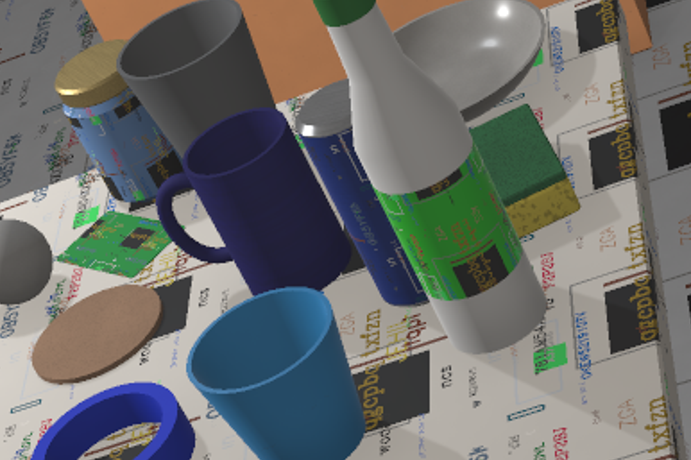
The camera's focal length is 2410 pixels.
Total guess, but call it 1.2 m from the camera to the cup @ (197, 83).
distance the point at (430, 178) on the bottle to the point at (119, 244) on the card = 0.4 m
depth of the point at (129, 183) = 1.6 m
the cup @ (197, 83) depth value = 1.5 m
